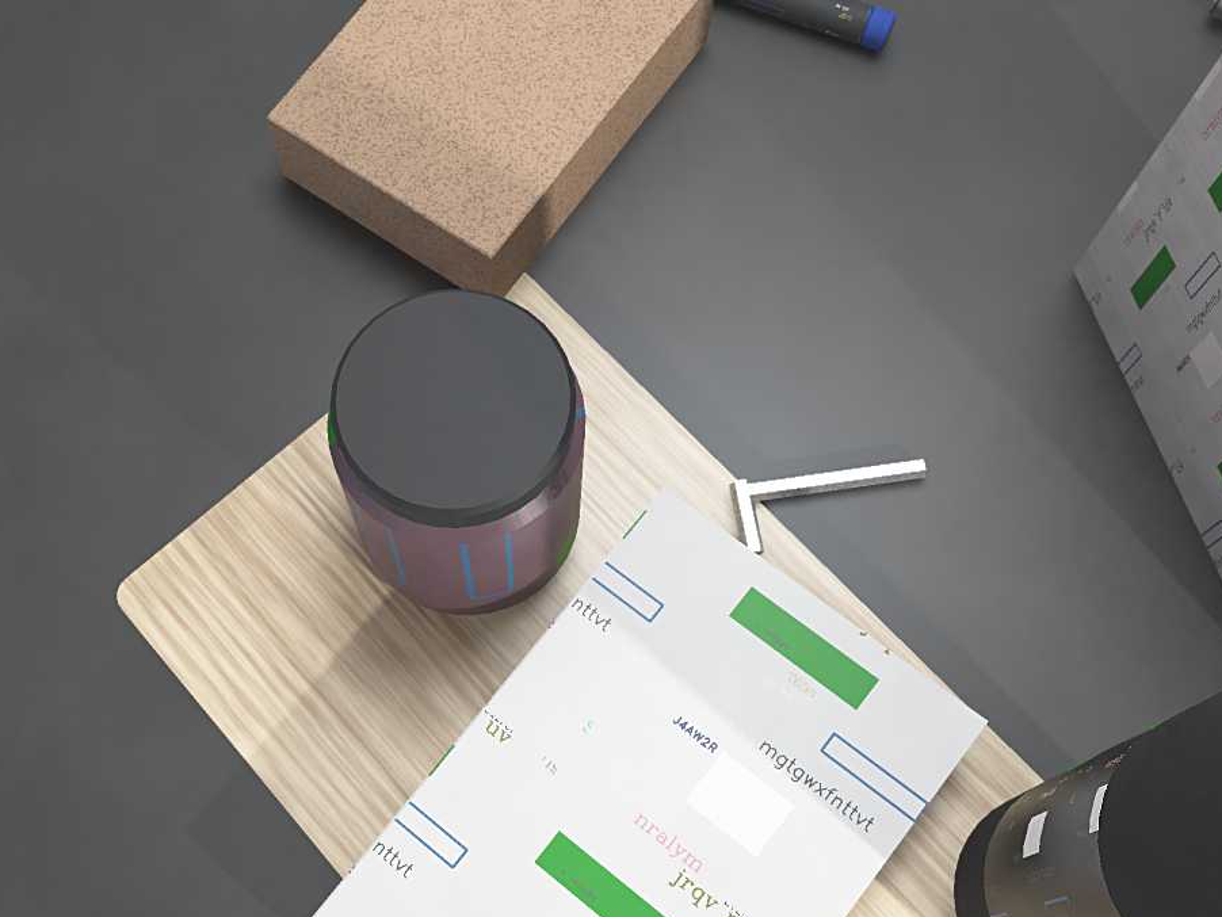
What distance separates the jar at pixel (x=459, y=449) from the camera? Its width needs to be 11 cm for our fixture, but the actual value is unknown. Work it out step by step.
Actual span ≈ 8.0 cm
Endpoints: (331, 451), (583, 451)
Apparent span = 583 - 331 = 252 px
Focal length ≈ 1580 px
Depth = focal length × actual span / apparent span = 1580 × 8.0 / 252 = 50.2 cm
